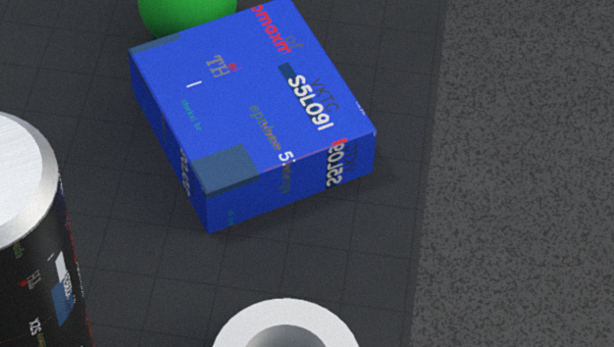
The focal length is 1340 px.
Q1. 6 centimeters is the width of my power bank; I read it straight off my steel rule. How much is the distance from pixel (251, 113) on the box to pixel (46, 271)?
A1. 15.6 centimeters

